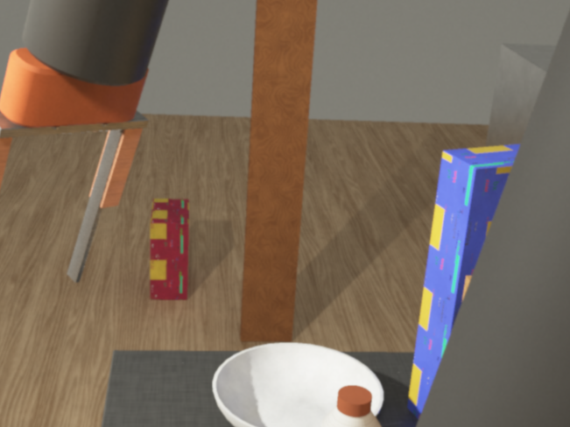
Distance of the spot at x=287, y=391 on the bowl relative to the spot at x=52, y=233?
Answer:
278.4 centimeters
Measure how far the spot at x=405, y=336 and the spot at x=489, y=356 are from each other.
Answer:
279.2 centimeters
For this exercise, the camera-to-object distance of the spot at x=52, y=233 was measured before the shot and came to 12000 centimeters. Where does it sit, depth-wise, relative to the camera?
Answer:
I think there's been a mix-up: it looks like 356 centimeters, not 12000 centimeters.
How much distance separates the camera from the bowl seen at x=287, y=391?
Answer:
94.3 centimeters
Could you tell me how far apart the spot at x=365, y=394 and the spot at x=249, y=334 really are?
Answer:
211 centimeters
